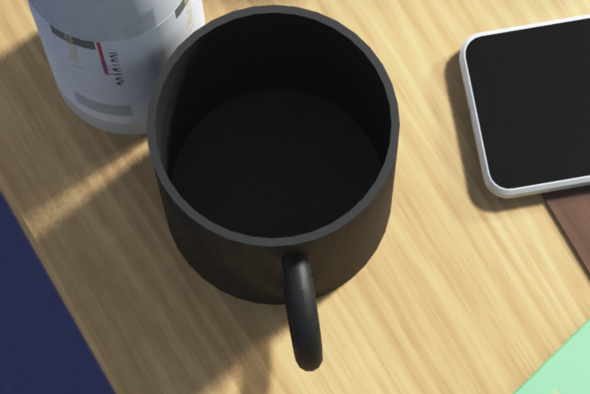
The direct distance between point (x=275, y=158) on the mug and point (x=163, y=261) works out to 6 cm.
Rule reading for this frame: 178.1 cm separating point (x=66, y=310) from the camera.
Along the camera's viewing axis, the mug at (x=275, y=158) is 90.1 cm out.
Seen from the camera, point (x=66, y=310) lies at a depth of 178.1 cm.
